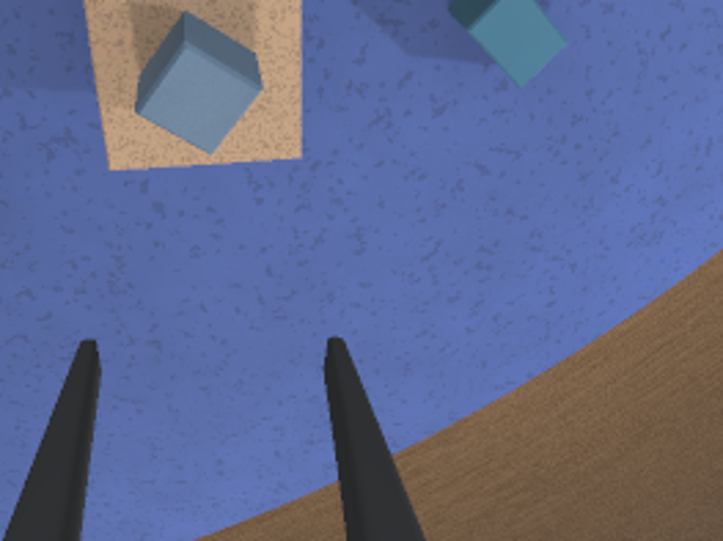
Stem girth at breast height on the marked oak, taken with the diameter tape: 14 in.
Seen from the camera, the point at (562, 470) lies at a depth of 91 in.
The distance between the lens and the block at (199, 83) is 7 in.
